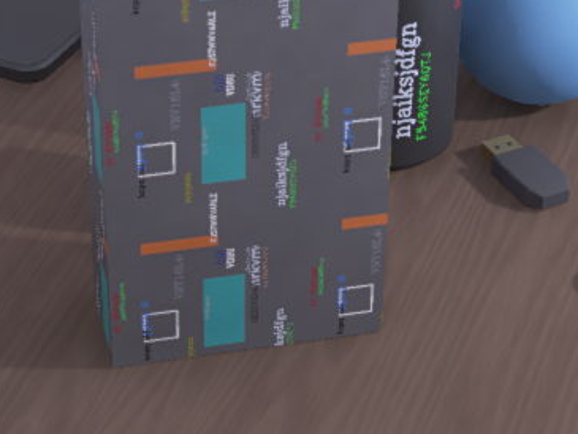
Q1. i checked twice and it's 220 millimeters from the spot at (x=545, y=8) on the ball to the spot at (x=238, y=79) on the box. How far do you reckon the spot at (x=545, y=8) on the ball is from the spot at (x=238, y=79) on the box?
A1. 220 millimeters

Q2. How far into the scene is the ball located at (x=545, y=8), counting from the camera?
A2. 928 millimeters

